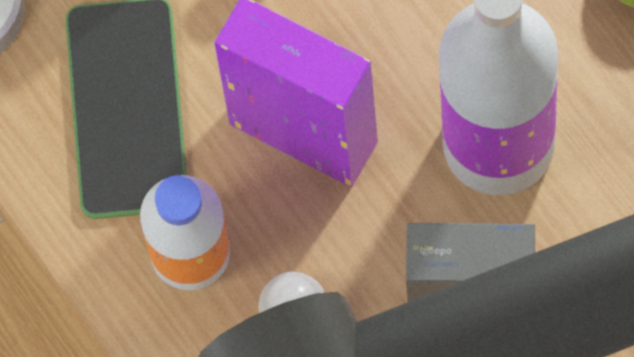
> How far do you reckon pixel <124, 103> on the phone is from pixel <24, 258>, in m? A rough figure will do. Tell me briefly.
approx 0.7 m
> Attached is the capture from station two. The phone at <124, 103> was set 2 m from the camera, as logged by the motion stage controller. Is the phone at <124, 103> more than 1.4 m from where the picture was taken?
Yes.
